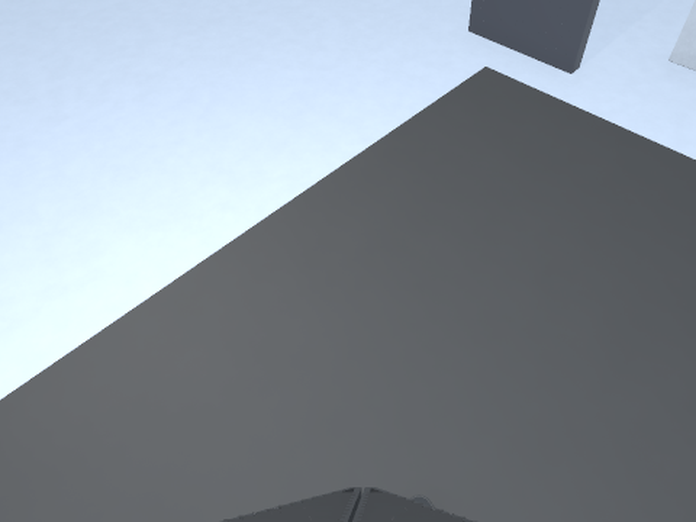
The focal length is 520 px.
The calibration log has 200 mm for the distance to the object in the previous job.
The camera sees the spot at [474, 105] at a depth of 739 mm.
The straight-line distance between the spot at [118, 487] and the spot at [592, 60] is 2343 mm.
